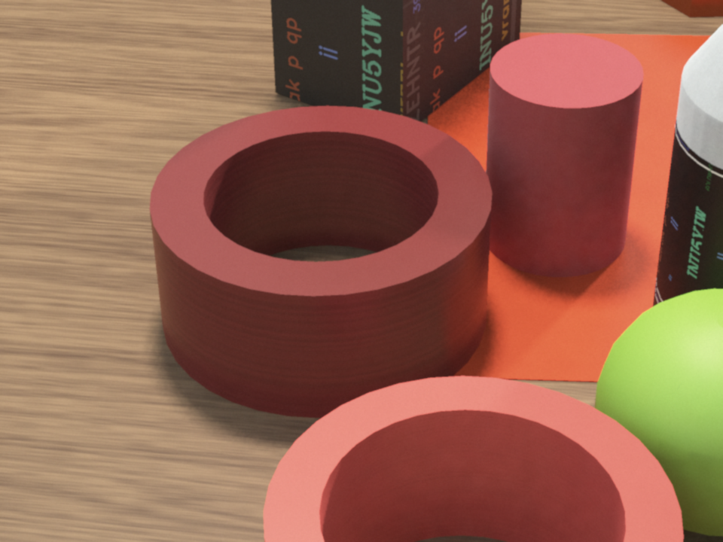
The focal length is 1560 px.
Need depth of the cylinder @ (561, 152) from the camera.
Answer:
51.5cm
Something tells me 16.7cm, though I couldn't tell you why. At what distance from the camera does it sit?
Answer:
51.5cm
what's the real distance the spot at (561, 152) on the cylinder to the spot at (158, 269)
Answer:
13.8cm
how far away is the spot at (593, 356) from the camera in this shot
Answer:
51cm
